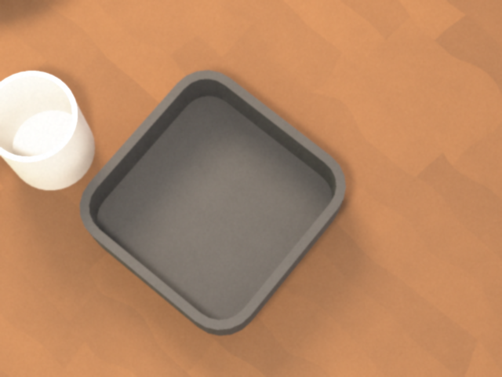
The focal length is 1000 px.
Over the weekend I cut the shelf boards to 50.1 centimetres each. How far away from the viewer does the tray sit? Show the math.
Physical size ≈ 15.9 cm
Edge pixels: (133, 133), (295, 267)
Apparent size = √((295 − 133)² + (267 − 133)²) = 210 px
Depth = focal length × physical size ÷ apparent size = 1000 × 15.9 ÷ 210 = 75.7 cm
